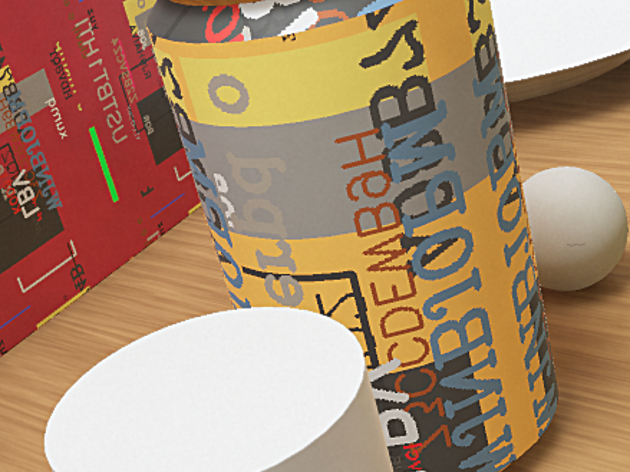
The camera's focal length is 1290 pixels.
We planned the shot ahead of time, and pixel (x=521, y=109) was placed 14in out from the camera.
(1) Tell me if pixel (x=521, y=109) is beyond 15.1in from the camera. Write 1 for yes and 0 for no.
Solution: 0
